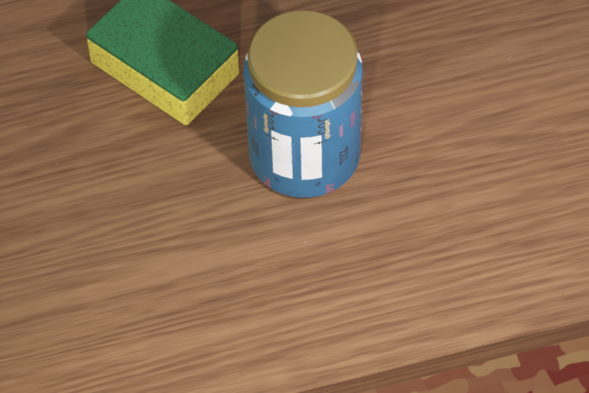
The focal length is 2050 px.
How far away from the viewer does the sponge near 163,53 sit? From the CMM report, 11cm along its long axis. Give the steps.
Physical span ≈ 11.0 cm (given)
Edges: (106, 14), (221, 91)
Span in the image = √((221 − 106)² + (91 − 14)²) = 138 px
Depth = focal length × physical span ÷ span in the image = 2050 × 11.0 ÷ 138 = 163.4 cm
